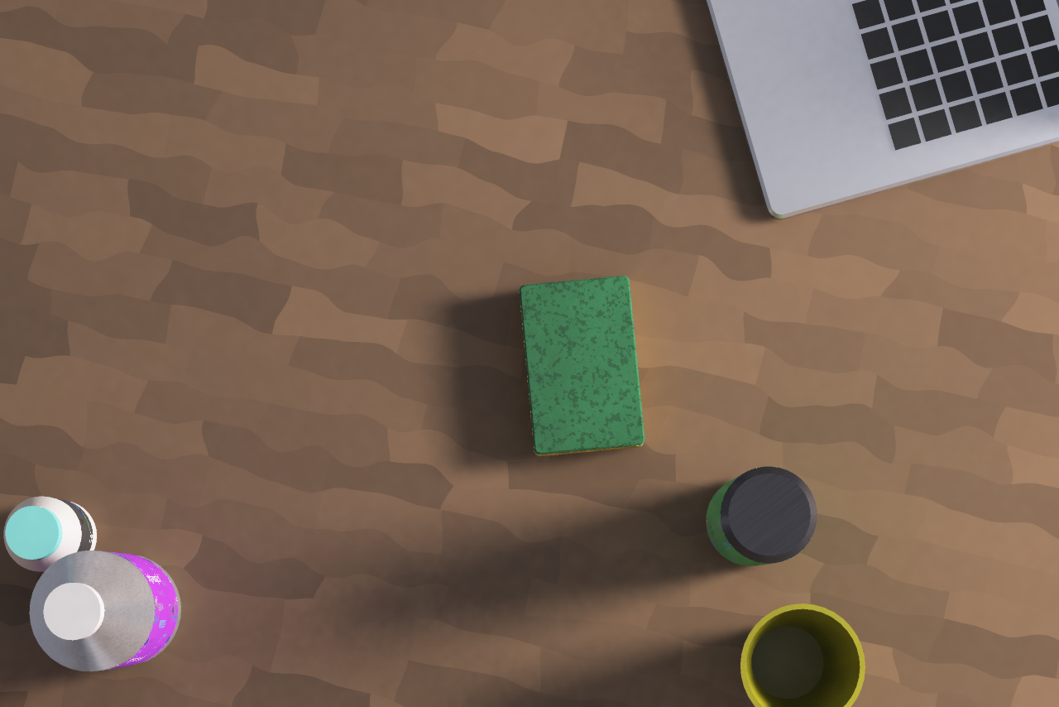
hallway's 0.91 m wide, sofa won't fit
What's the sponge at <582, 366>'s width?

0.07 m

